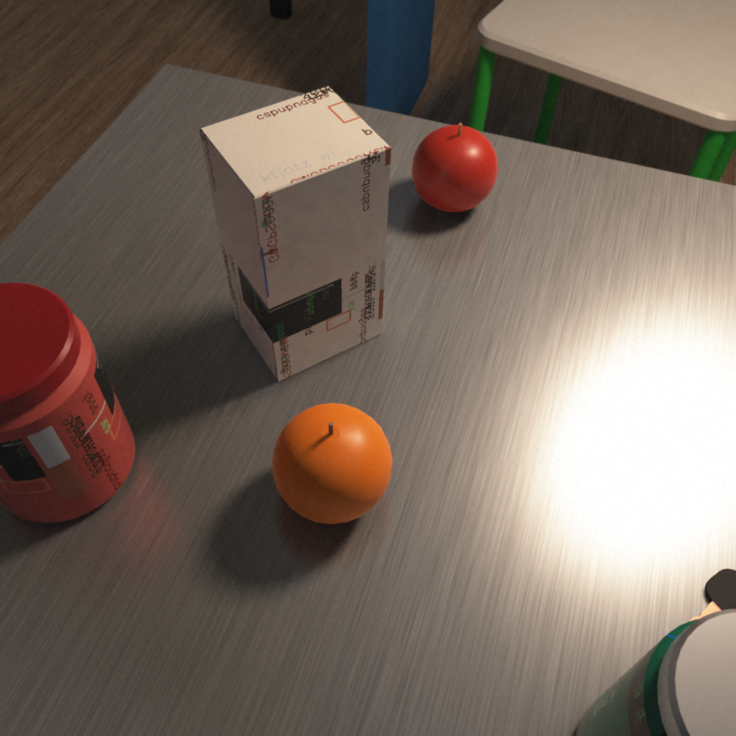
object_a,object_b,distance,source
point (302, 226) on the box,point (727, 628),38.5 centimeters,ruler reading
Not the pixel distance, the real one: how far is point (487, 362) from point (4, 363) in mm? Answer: 421 millimeters.
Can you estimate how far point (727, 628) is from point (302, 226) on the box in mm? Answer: 385 millimeters.
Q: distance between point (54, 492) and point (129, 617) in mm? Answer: 111 millimeters.
